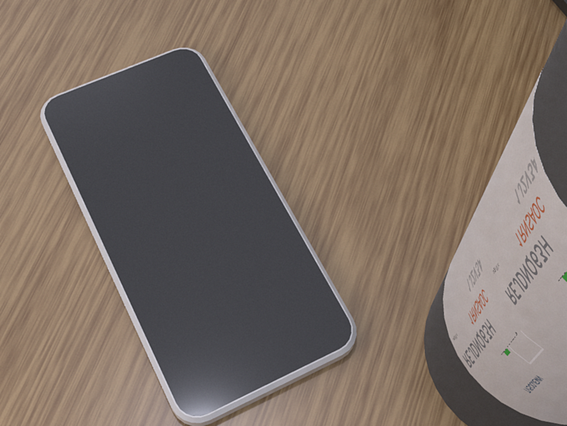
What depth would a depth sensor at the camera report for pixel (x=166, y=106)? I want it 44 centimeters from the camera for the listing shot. I'd estimate 36.9 centimeters.
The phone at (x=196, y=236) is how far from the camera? 34.3 centimeters or so.
